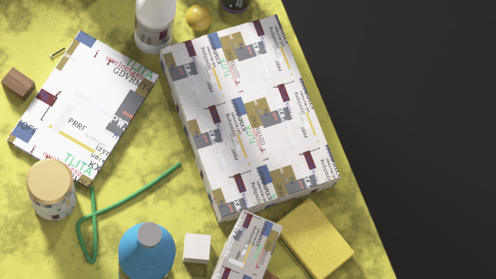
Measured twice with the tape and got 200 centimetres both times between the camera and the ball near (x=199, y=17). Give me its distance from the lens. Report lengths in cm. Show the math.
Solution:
Distance = 200.0 cm (from the question)
So the depth is 200.0 cm.
